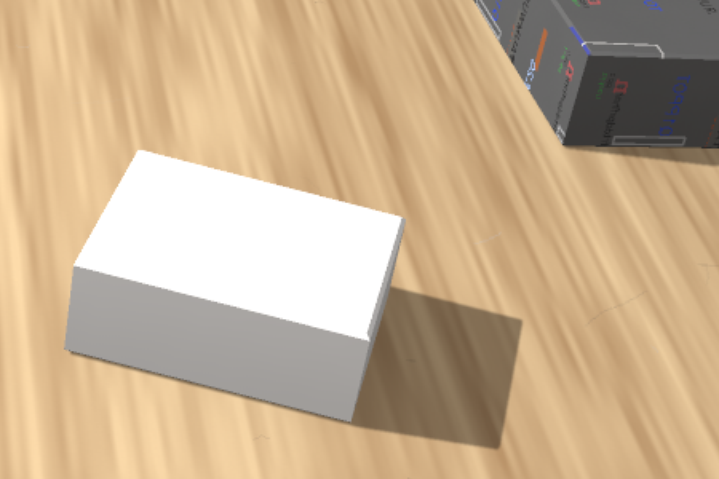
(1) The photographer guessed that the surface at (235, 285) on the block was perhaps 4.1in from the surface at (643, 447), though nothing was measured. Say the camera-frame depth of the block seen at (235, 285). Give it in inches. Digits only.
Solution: 13.1
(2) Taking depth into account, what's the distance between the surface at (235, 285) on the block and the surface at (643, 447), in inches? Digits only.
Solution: 3.4
